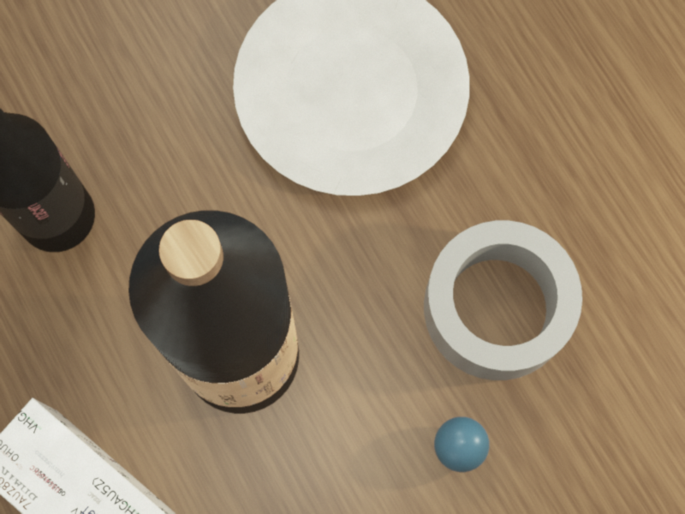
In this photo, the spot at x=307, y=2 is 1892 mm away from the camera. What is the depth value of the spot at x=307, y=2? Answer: 1892 mm.
